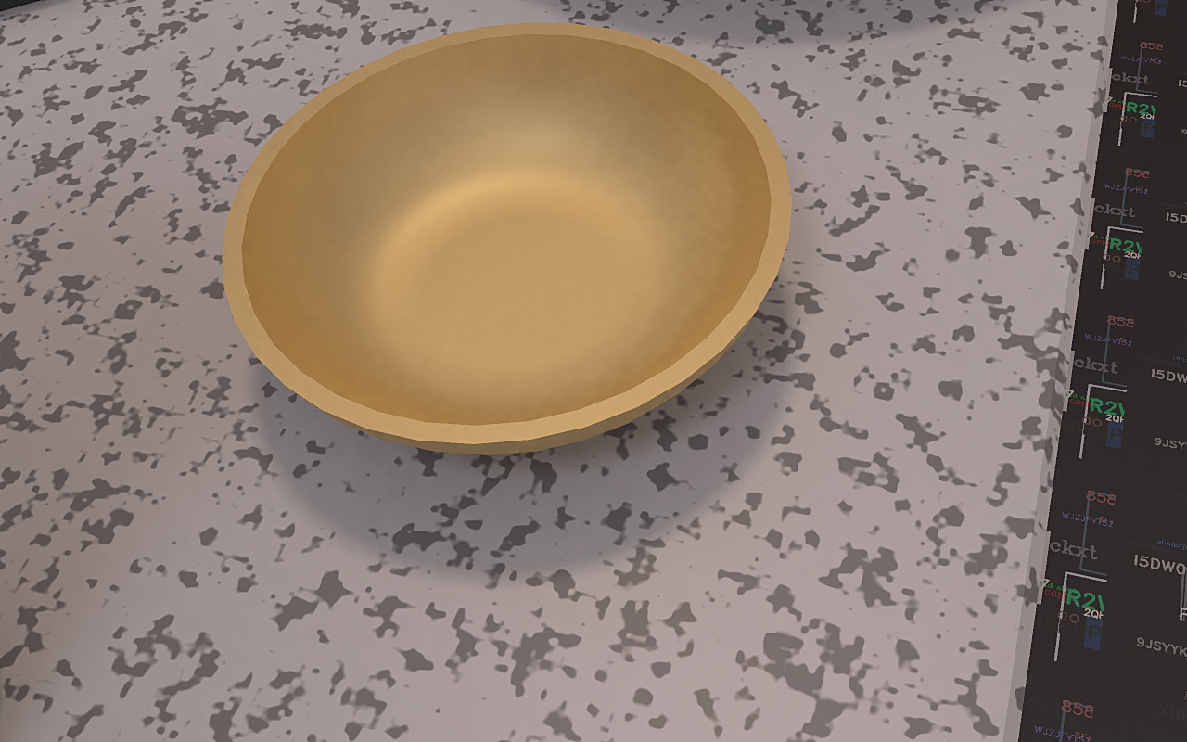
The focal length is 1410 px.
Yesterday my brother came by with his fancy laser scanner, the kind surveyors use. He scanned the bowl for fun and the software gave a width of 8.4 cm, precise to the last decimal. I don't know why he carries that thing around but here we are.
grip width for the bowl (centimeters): 8.4
